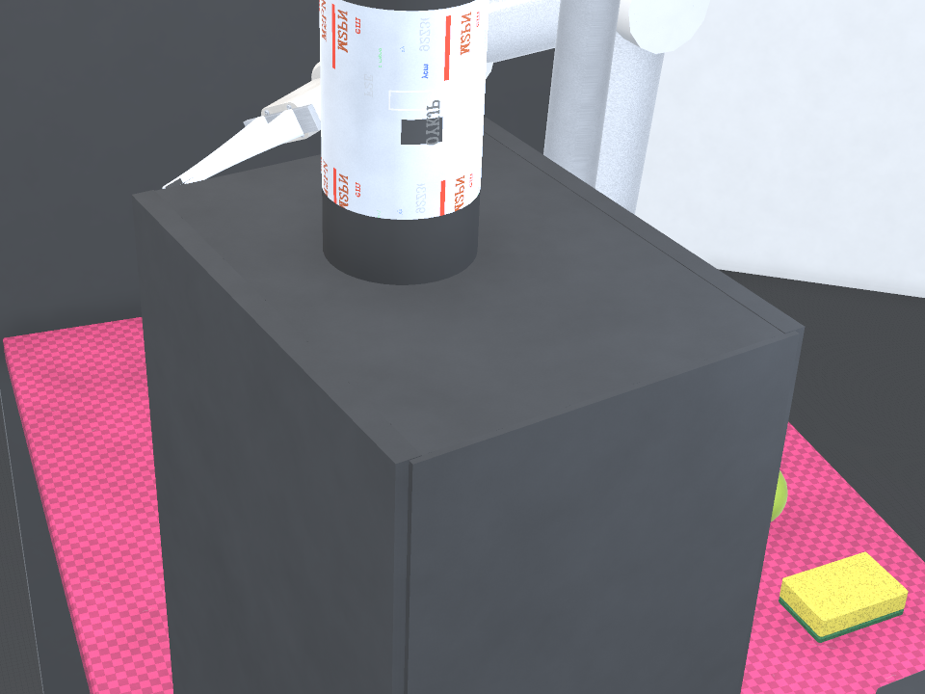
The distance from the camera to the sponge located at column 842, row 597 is 1.35 meters.
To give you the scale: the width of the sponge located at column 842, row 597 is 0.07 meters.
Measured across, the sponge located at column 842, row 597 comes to 0.07 meters.
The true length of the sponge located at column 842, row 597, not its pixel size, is 0.11 meters.
